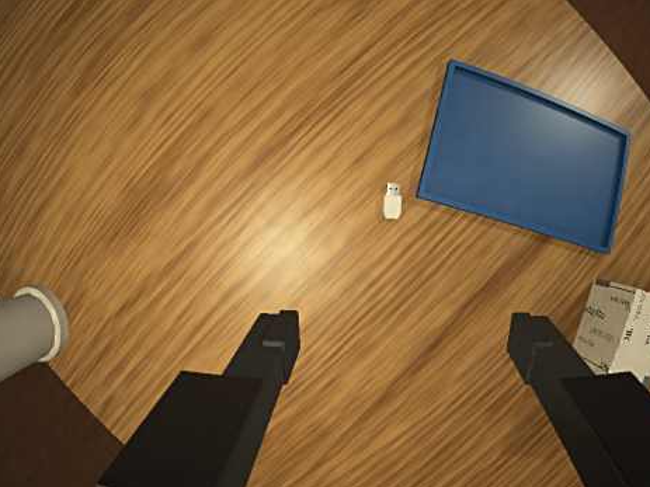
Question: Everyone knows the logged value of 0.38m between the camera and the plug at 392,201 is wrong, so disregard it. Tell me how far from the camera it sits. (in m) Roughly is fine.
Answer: 0.39

